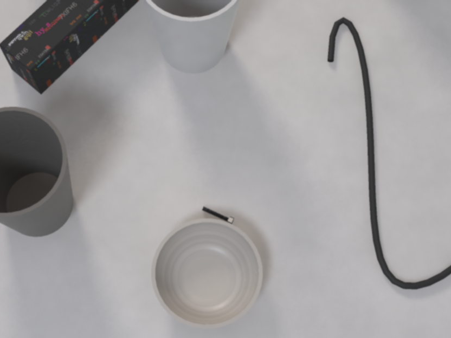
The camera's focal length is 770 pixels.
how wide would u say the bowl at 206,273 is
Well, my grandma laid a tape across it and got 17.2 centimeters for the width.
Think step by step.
Real span = 17.2 cm (as stated)
There's nothing to calculate: the width is 17.2 cm.
